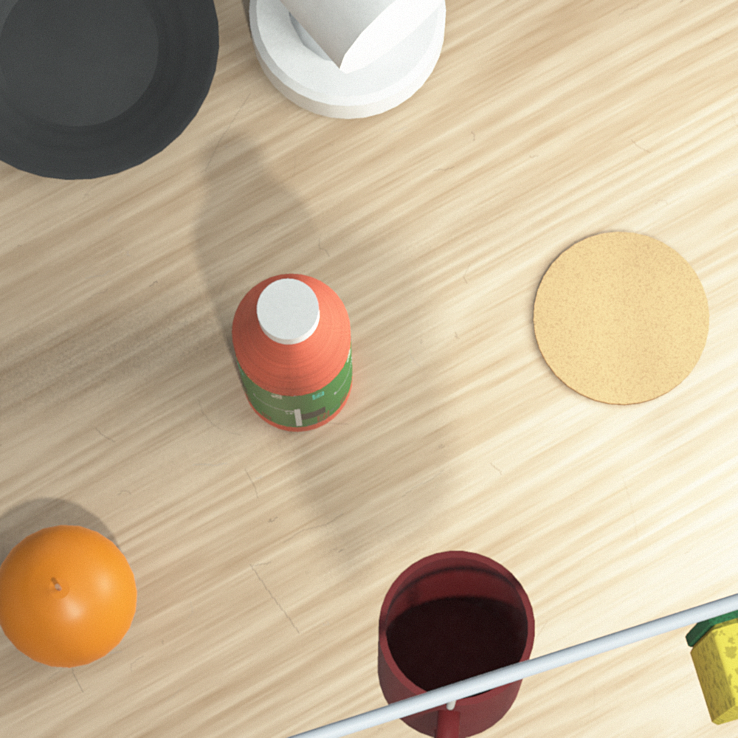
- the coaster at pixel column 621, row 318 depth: 1.76 m
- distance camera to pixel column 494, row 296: 1.76 m
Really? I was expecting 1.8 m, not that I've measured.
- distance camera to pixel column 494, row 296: 1.76 m
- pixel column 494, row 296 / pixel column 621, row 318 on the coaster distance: 0.07 m
